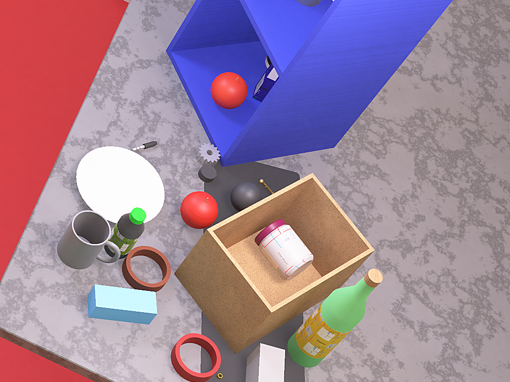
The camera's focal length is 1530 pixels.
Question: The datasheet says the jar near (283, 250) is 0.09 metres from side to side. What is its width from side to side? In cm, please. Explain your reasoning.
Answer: Physical size ~ 9.0 cm (given)
Answer: 9.0 cm
